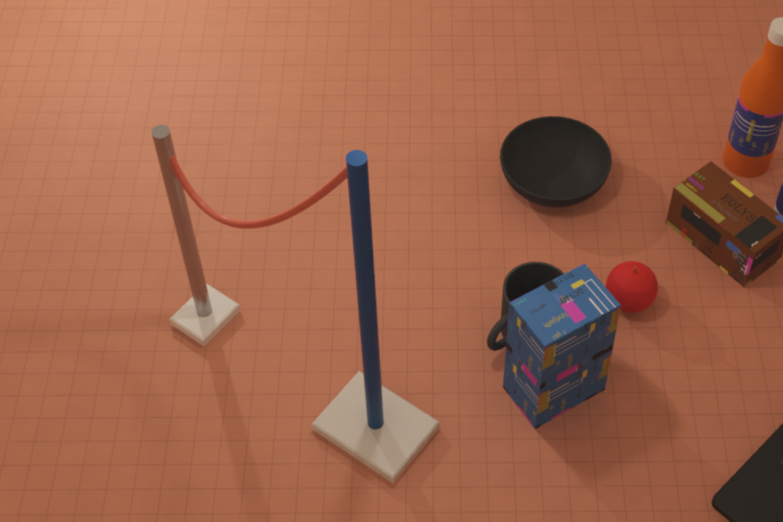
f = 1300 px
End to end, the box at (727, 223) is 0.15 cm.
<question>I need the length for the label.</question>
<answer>About 0.15 metres, going by the photo. Is 0.15 cm a typo?</answer>
